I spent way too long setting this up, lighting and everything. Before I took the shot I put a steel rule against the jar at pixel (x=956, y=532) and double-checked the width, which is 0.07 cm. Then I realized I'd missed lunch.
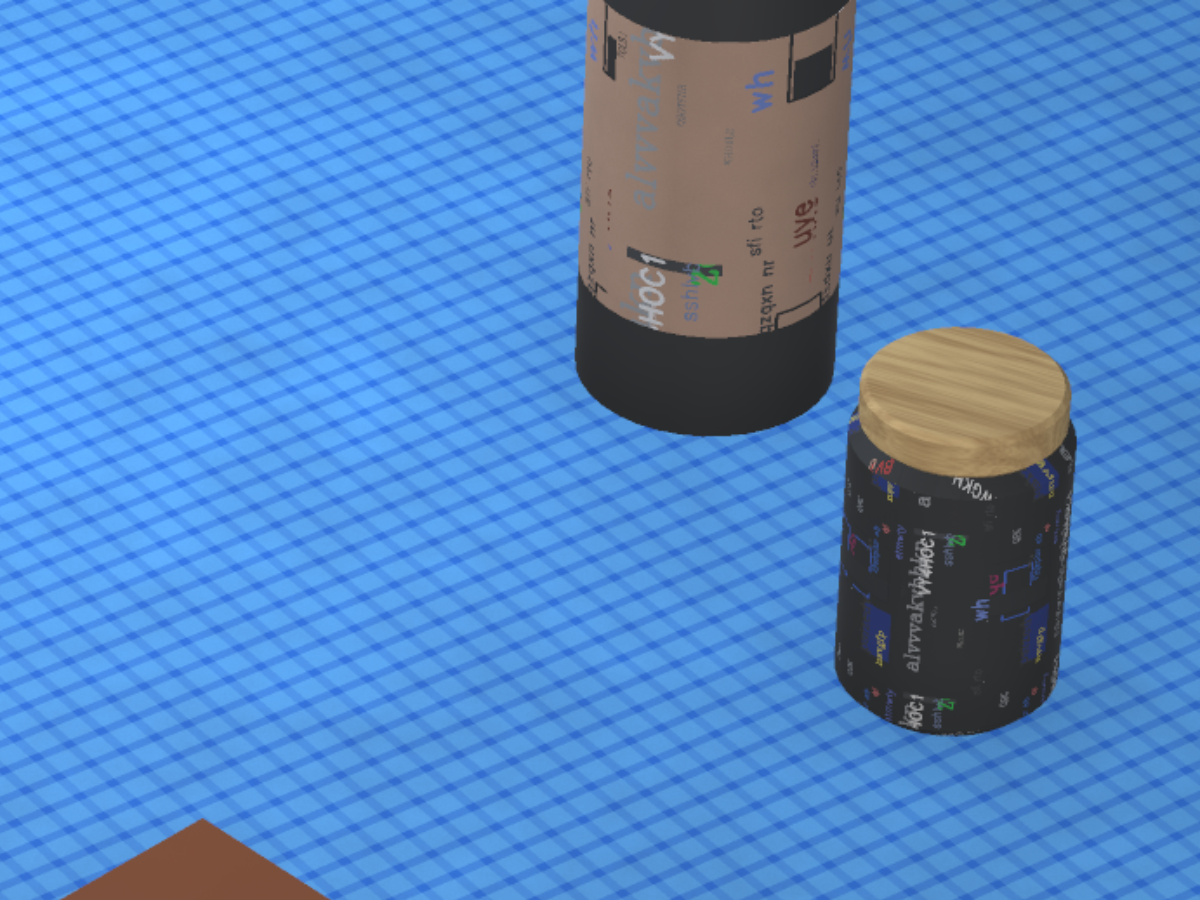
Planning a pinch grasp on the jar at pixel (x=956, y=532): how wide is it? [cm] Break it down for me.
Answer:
0.07 cm can't be right, so I'll go by the picture.
Distance from the camera ≈ 259.2 cm
Endpoints: (843, 524), (1068, 539)
Size in pixels = √((1068 − 843)² + (539 − 524)²) = 225 px
Focal length ≈ 8240 px
Real size = distance from the camera × size in pixels ÷ focal length = 259.2 × 225 ÷ 8240 = 7.1 cm
